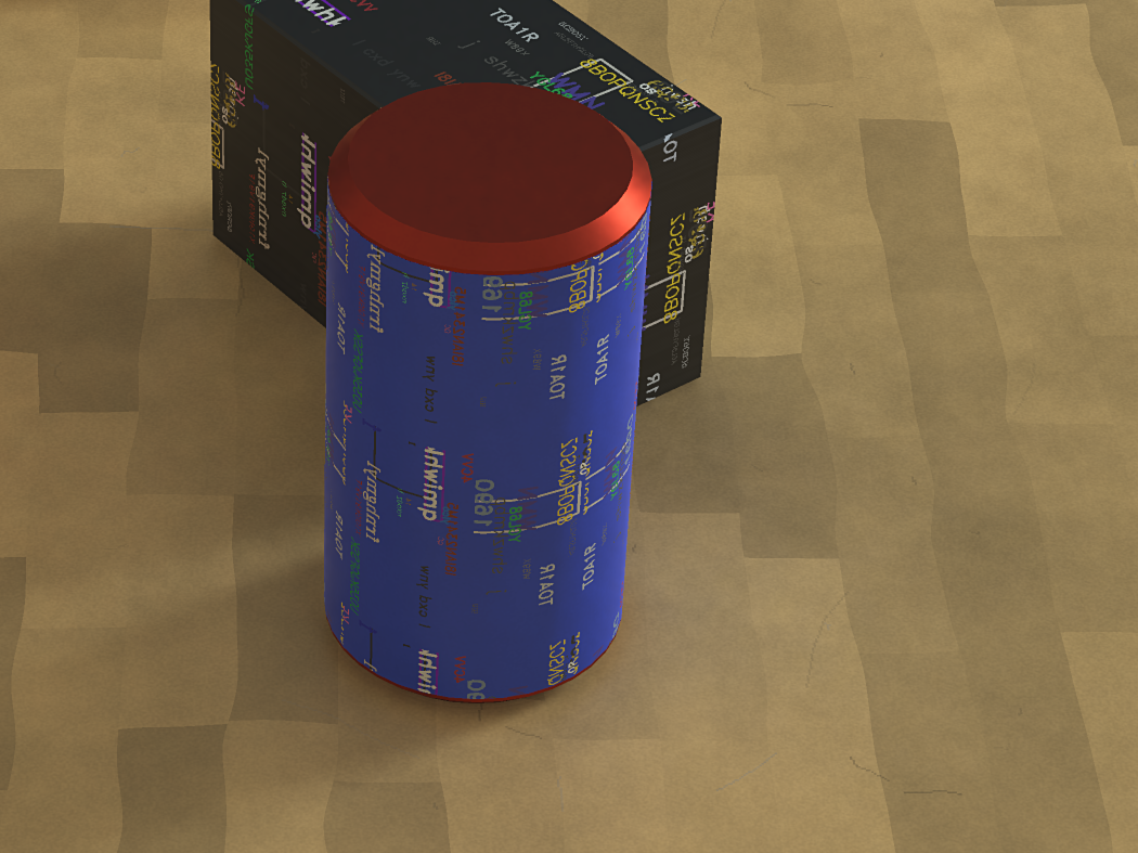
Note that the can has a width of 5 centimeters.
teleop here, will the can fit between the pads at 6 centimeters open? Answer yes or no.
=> yes
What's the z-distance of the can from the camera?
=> 59 centimeters
